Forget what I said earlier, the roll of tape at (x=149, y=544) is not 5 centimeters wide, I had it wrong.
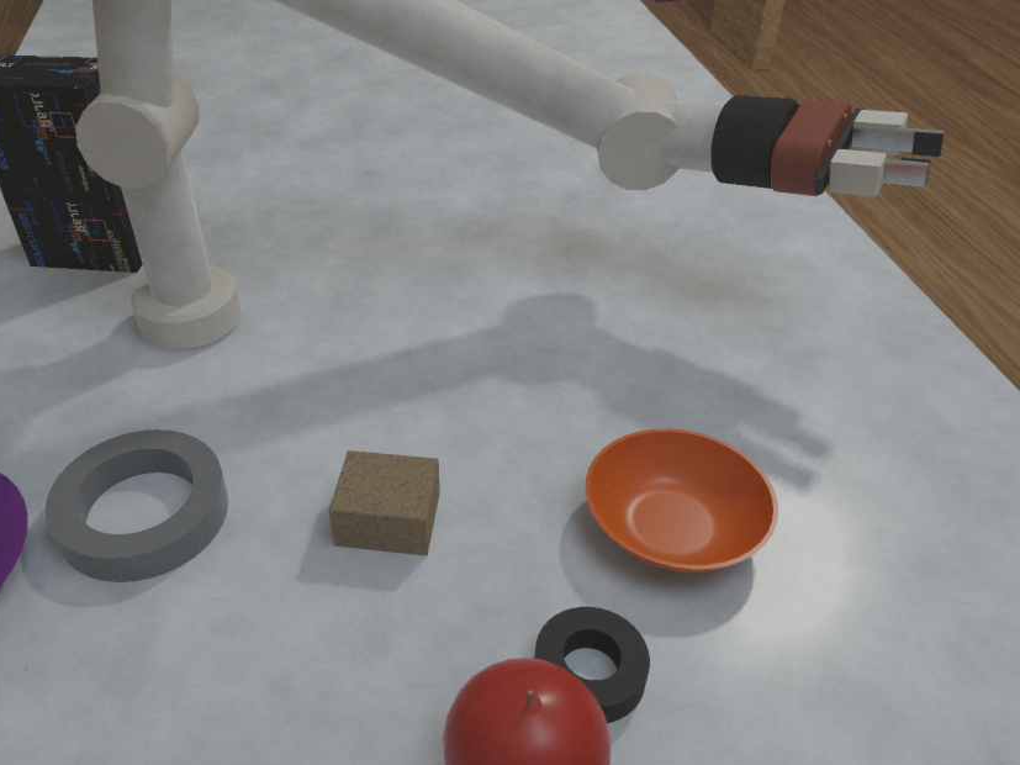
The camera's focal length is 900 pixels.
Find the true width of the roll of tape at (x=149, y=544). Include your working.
Depth: about 58.6 cm
Edge pixels: (52, 534), (223, 477)
Span in pixels = sqrt((223 - 52)^2 + (534 - 477)^2) = 180 px
Physical span = depth * span in pixels / focal length = 58.6 * 180 / 900 = 11.7 cm
